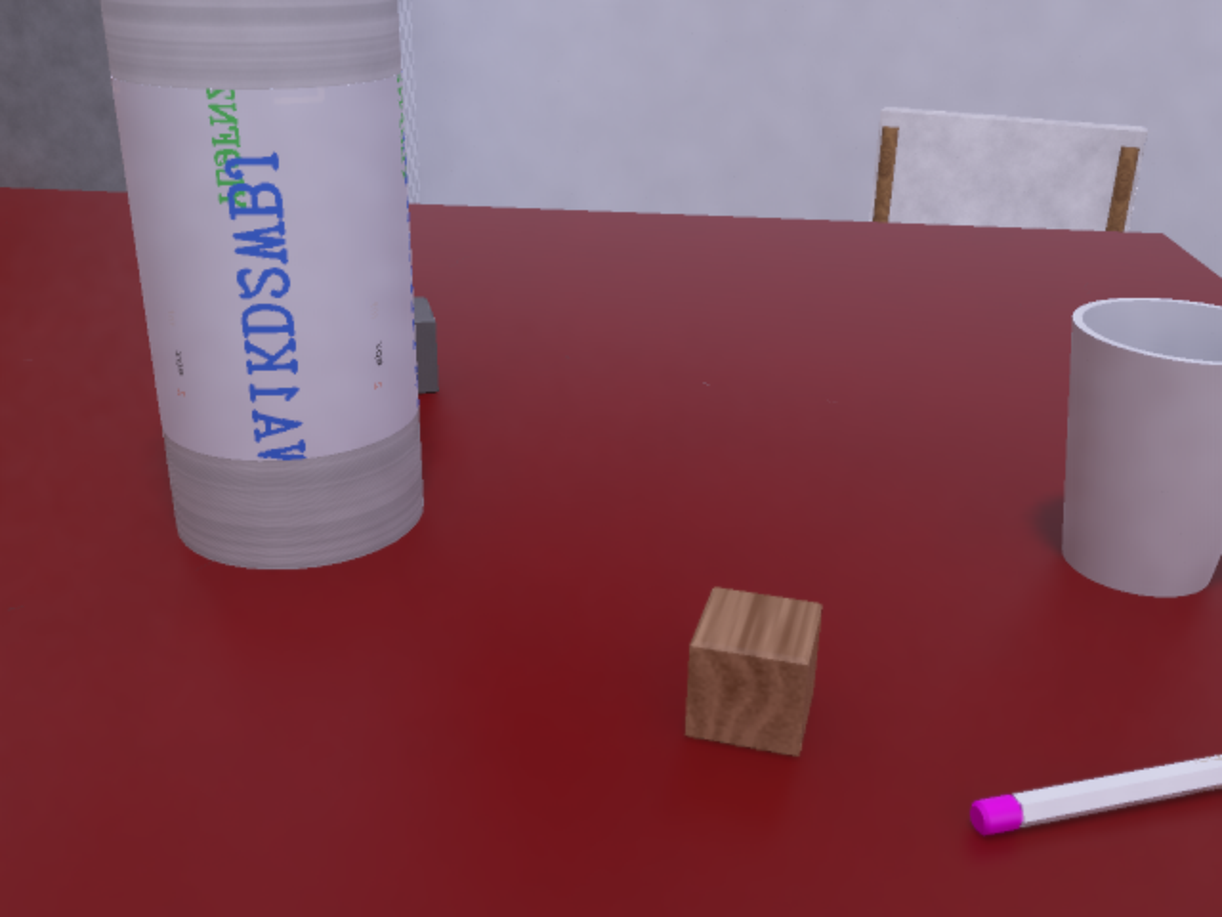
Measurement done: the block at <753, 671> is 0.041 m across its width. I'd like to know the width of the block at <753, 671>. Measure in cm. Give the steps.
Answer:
Real size = 4.1 cm (your figure)
There's nothing to calculate: the width is 4.1 cm.
